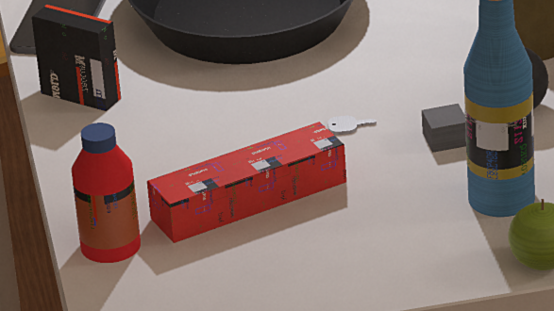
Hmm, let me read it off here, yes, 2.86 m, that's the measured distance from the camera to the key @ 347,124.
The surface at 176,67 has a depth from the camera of 2.97 m.
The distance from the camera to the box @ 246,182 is 2.73 m.
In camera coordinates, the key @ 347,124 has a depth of 2.86 m.
